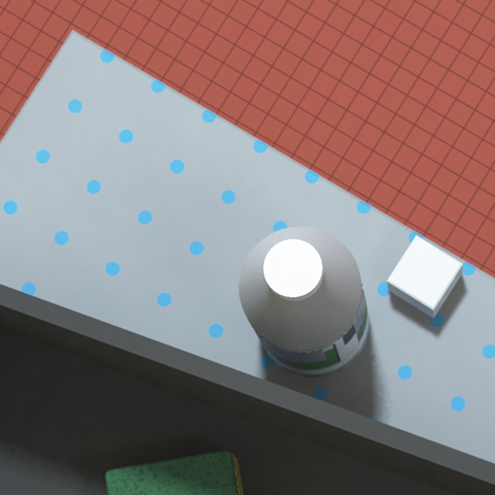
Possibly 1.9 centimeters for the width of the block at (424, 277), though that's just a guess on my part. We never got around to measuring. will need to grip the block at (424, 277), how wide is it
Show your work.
Depth ≈ 119.9 cm
Edge pixels: (399, 260), (450, 292)
Size in pixels = √((450 − 399)² + (292 − 260)²) = 60 px
Focal length ≈ 2040 px
Physical size = depth × size in pixels ÷ focal length = 119.9 × 60 ÷ 2040 = 3.5 cm
